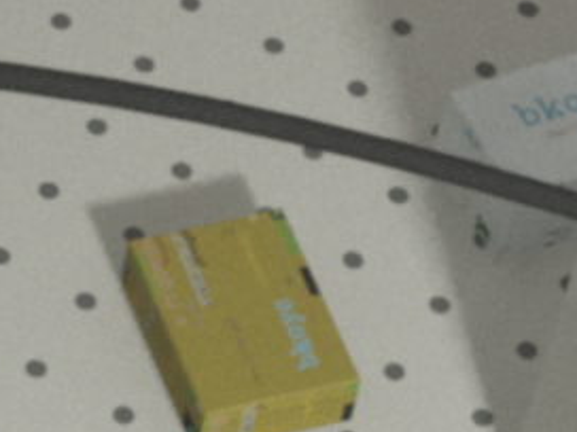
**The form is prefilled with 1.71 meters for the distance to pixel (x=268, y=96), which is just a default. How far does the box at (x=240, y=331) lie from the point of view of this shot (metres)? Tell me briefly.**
Depth: 1.72 meters.

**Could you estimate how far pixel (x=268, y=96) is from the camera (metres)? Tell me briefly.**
Around 1.81 meters.

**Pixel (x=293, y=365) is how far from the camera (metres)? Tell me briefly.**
About 1.72 meters.

